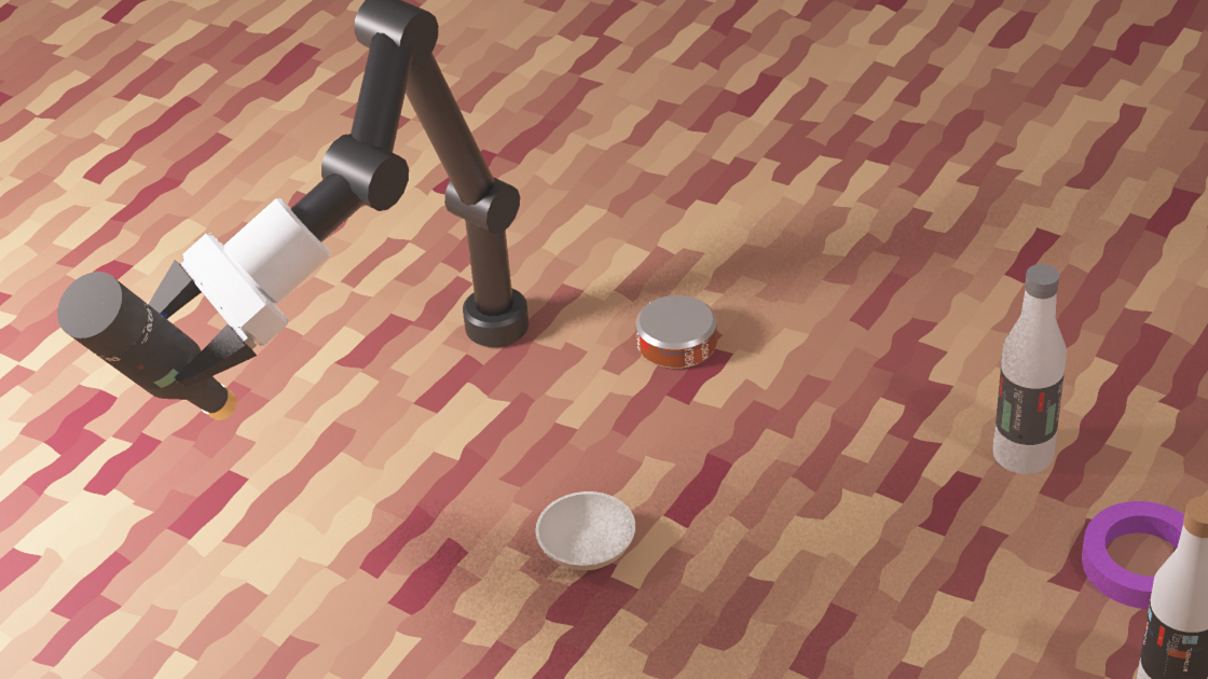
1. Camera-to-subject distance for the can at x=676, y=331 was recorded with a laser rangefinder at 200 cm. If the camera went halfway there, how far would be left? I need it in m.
1
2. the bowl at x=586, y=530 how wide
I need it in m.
0.09
